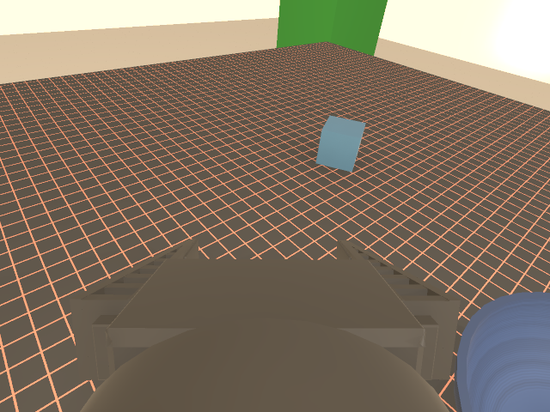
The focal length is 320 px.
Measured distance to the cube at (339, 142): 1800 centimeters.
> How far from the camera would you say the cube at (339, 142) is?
1800 centimeters can't be right. It looks like about 25 centimeters.
